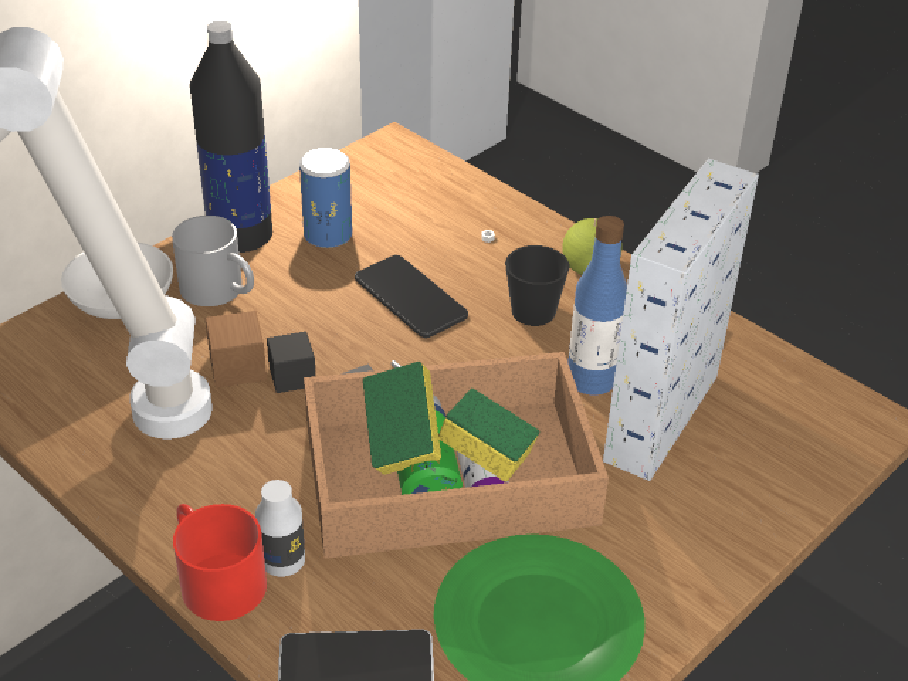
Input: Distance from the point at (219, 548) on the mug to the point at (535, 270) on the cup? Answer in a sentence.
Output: I'd say 0.56 m.
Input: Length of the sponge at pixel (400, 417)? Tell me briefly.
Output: Probably 0.11 m.
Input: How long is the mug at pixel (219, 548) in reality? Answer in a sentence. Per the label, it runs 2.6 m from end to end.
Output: About 0.12 m, going by the photo. Is 2.6 m a typo?
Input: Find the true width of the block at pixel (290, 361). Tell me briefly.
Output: About 0.05 m.
